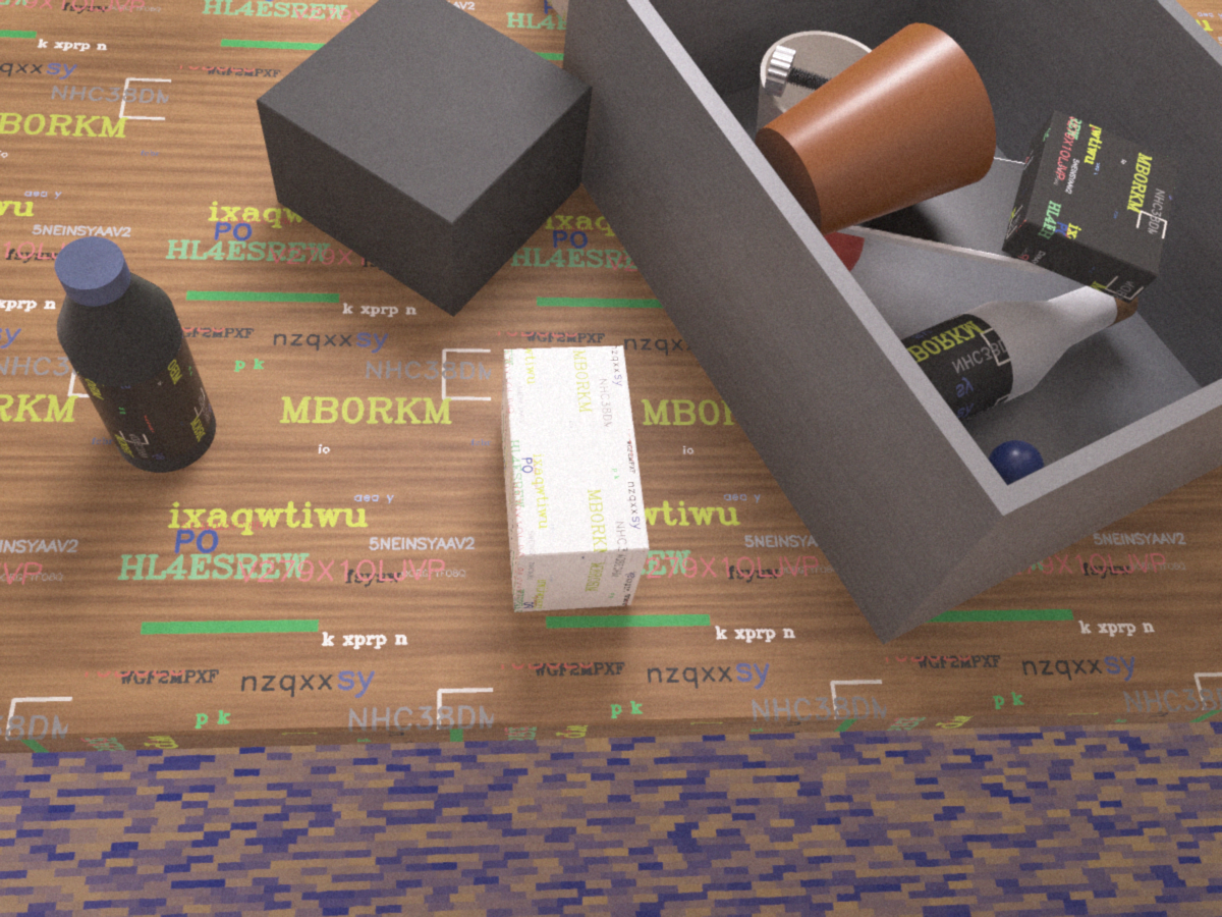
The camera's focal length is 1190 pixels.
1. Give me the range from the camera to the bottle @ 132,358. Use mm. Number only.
572
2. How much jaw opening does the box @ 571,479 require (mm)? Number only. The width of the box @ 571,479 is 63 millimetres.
63
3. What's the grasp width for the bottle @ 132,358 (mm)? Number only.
50
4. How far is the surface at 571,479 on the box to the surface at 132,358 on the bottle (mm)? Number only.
201
